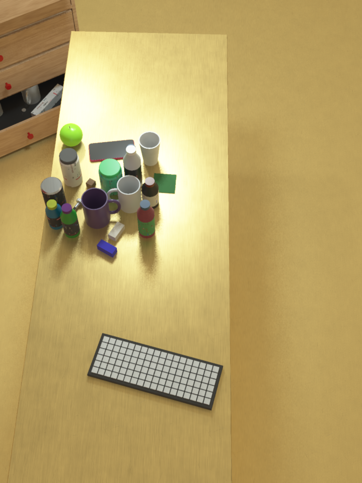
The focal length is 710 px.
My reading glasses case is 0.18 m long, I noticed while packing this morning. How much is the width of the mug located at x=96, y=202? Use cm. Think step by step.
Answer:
Distance from the camera ≈ 220.1 cm
Opposite edges: (82, 195), (109, 219)
Apparent size = √((109 − 82)² + (219 − 195)²) = 36 px
True size = distance from the camera × apparent size / focal length = 220.1 × 36 / 710 = 11.2 cm
